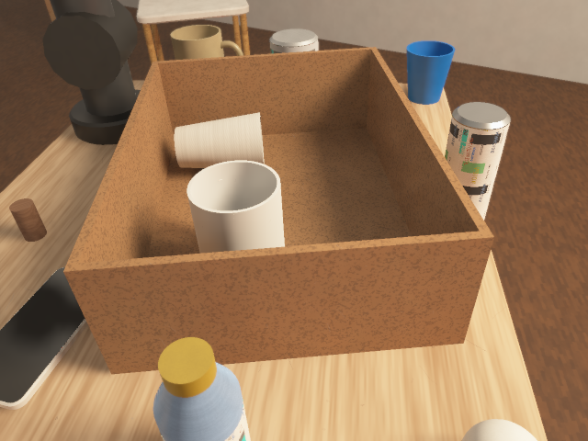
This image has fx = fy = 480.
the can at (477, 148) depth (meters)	0.455
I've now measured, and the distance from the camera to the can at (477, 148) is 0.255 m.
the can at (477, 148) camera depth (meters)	0.255
